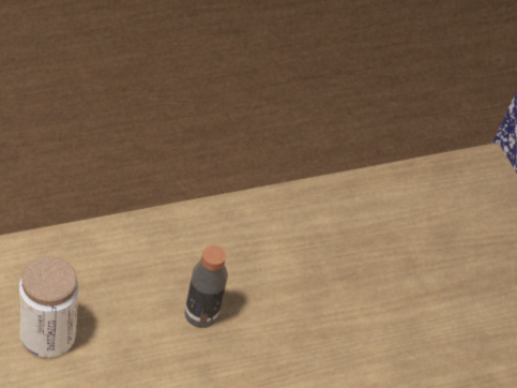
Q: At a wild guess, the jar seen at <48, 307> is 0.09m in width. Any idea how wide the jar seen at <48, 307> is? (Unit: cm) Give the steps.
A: Distance from the camera ≈ 150.3 cm
Edge pixels: (19, 306), (76, 306)
Span in the image = 76 - 19 = 57 px
Focal length ≈ 1210 px
Actual span = distance from the camera × span in the image / focal length = 150.3 × 57 / 1210 = 7.1 cm
